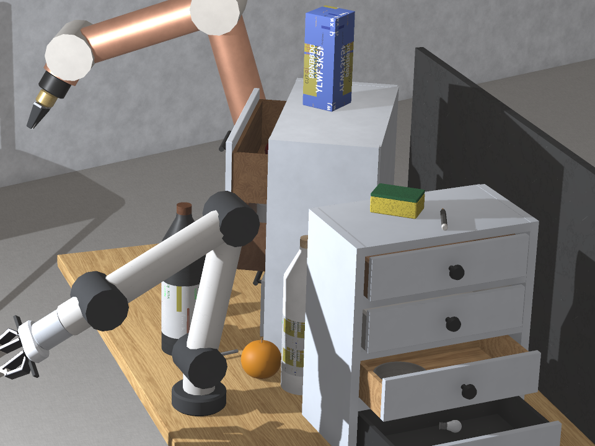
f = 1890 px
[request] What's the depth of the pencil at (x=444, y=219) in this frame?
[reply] 3.37 metres
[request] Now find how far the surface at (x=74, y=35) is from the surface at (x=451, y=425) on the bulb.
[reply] 1.33 metres
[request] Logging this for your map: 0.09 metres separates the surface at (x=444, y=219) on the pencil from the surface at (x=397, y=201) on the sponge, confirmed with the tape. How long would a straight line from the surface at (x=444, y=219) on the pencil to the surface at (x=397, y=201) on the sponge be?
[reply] 0.09 metres
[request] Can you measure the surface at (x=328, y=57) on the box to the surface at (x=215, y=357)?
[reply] 0.67 metres
